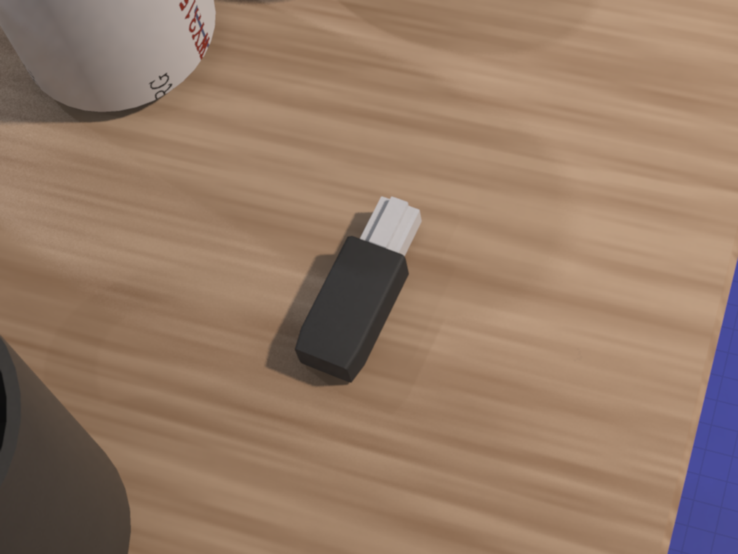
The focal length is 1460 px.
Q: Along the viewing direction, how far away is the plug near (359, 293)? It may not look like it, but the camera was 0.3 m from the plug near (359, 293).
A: 0.3 m
